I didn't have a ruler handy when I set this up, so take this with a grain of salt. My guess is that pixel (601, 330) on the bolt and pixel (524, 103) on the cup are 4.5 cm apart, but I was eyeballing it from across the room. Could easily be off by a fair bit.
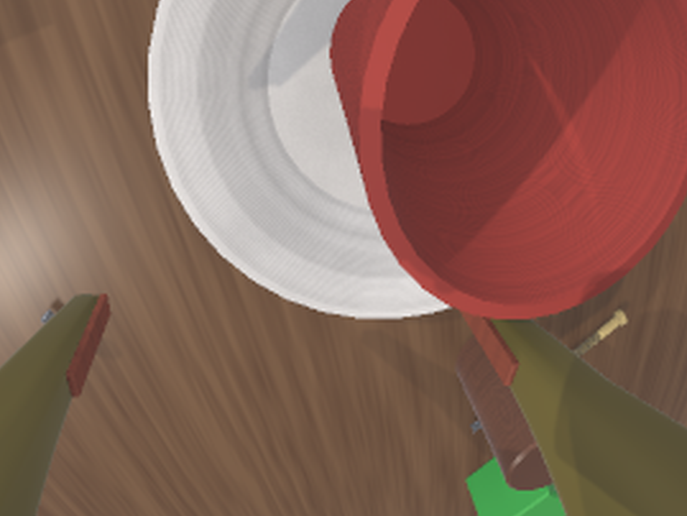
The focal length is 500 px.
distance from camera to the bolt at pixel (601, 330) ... 22.1 cm
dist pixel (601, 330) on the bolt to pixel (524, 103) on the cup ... 14.6 cm
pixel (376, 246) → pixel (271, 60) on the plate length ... 6.9 cm
